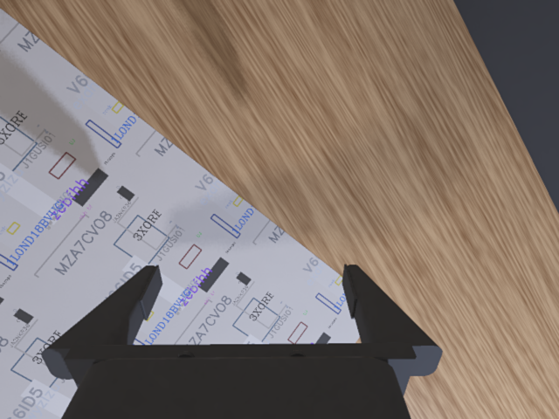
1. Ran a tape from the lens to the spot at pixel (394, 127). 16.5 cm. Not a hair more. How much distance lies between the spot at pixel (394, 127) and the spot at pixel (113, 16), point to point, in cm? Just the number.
13.5
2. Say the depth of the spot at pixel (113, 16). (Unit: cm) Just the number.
13.5
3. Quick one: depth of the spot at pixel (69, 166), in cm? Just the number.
13.4
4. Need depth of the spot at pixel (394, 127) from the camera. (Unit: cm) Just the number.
16.5
